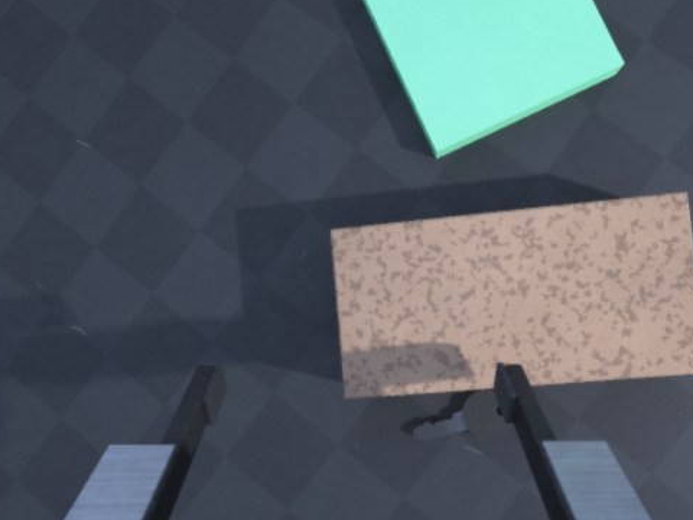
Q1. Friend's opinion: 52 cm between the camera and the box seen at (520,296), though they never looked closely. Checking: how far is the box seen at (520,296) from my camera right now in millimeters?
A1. about 166 mm

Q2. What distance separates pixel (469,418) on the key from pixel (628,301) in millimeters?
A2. about 71 mm

